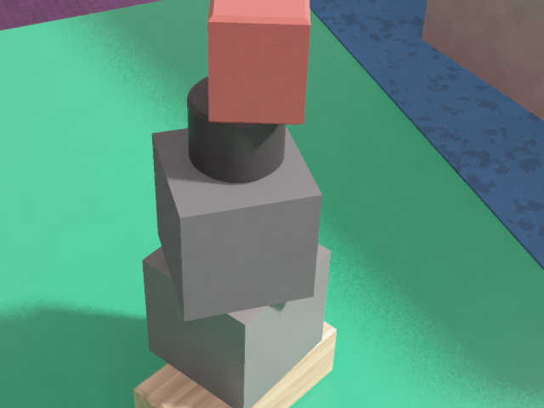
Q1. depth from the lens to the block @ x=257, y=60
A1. 25.5 cm

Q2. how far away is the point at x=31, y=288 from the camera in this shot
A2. 41 cm

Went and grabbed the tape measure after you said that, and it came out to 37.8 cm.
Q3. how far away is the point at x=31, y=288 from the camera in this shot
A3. 37.8 cm

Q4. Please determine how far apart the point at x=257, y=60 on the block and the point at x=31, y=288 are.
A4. 18.4 cm

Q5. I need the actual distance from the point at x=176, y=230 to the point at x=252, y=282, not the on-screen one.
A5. 2.9 cm

